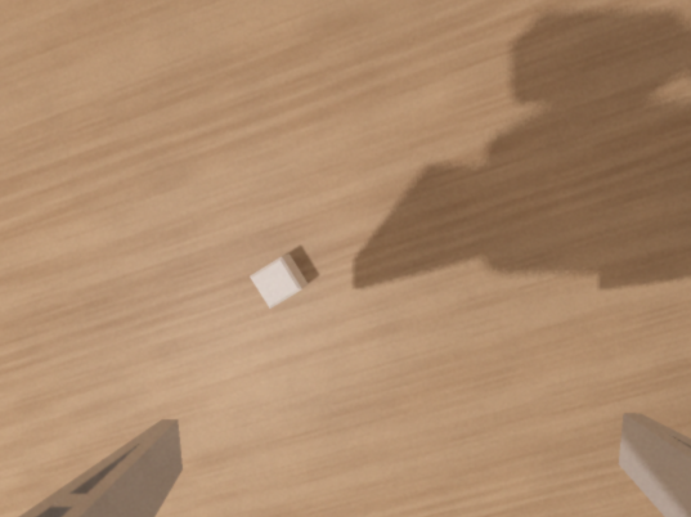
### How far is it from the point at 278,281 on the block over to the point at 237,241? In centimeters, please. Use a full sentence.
The straight-line distance between the point at 278,281 on the block and the point at 237,241 is 3.7 centimetres.

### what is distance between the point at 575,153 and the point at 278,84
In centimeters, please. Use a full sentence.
The segment joining the point at 575,153 and the point at 278,84 has a length of 15 centimetres.

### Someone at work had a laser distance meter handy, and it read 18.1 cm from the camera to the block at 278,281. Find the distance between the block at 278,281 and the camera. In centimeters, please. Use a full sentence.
The block at 278,281 sits 18.1 centimetres from the camera.

